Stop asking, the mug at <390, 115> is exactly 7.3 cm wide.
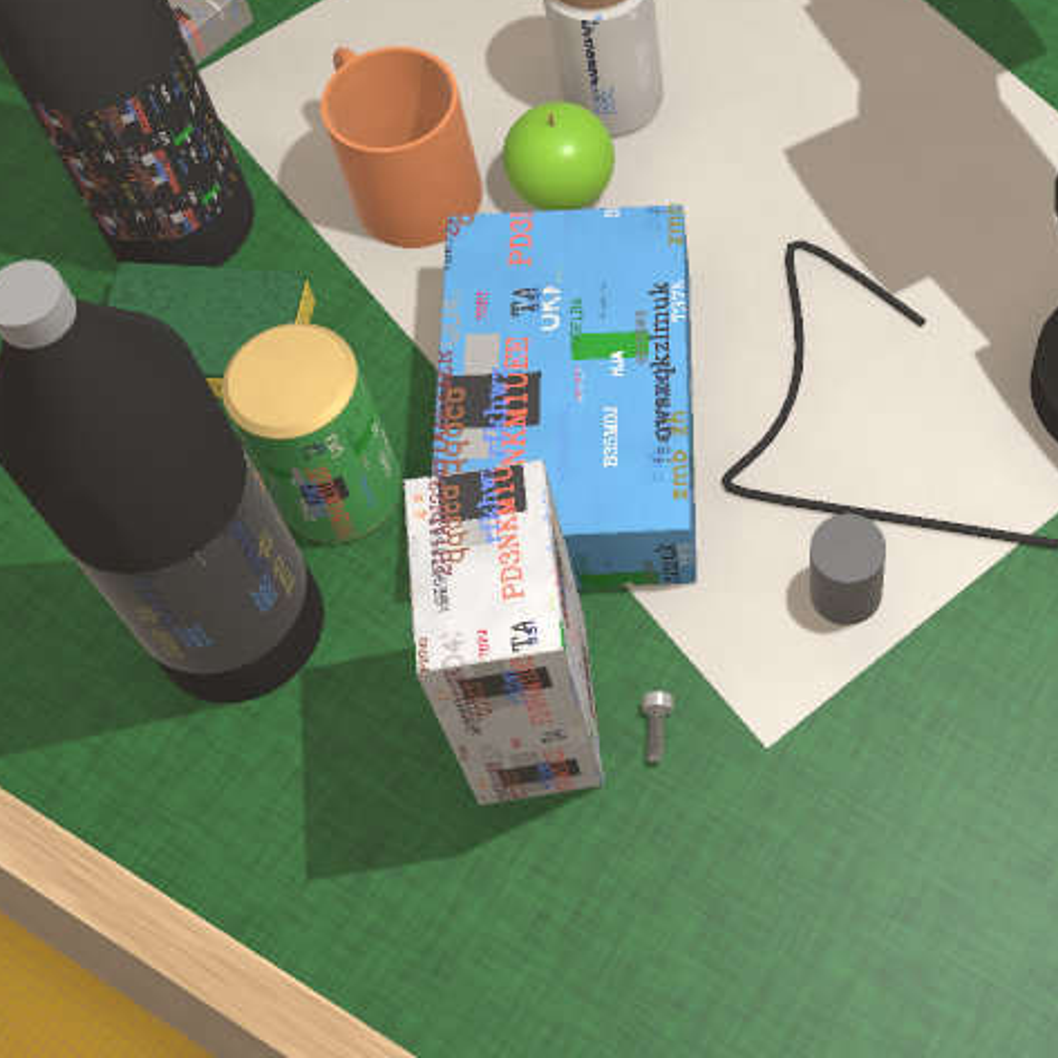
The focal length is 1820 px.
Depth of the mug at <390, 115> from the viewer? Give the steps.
Actual span ≈ 7.3 cm, as given
Endpoints: (338, 158), (466, 126)
Span in pixels = √((466 − 338)² + (158 − 126)²) = 132 px
Distance from the camera = focal length × actual span / span in pixels = 1820 × 7.3 / 132 = 100.7 cm
